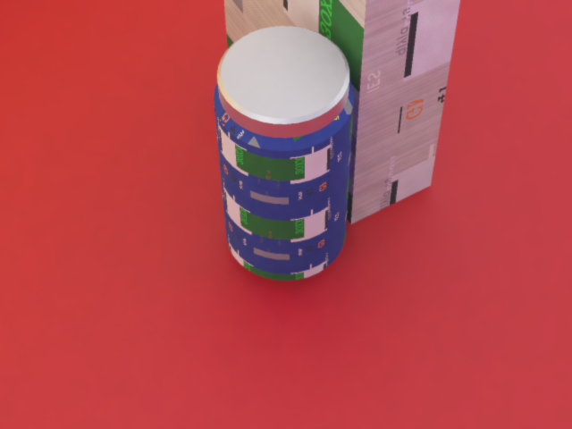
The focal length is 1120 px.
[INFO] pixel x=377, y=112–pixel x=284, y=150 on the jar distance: 0.08 m
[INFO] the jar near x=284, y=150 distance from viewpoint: 0.581 m
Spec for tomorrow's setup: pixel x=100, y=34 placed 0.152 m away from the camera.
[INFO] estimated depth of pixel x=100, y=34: 0.815 m
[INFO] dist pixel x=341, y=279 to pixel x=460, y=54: 0.21 m
